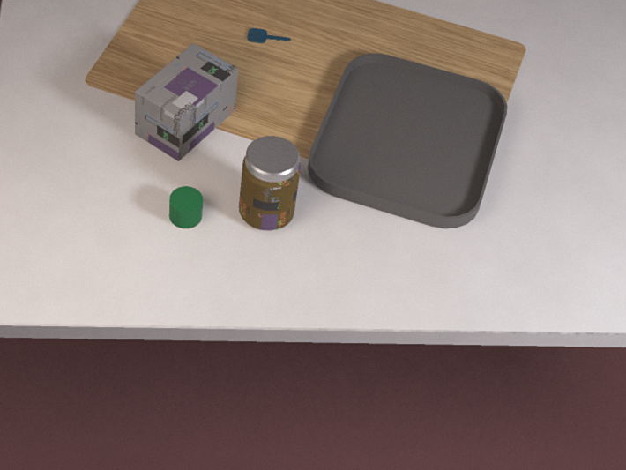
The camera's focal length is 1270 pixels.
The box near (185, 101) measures 10 cm across.
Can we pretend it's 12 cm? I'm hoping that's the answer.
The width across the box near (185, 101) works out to 10 cm.
